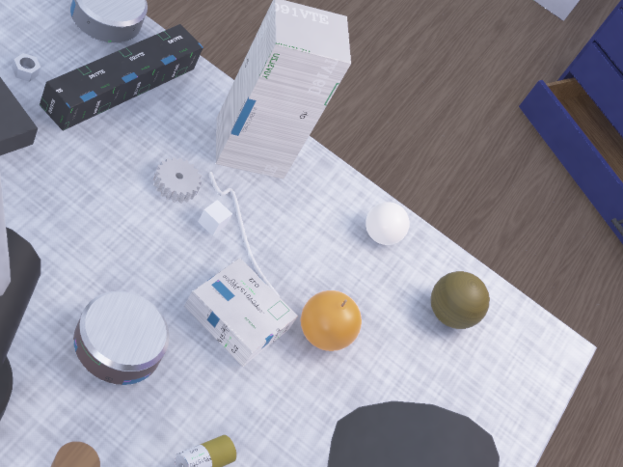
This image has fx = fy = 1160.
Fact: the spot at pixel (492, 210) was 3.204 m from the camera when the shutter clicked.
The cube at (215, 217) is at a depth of 1.559 m.
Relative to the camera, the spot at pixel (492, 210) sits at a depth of 3.204 m.
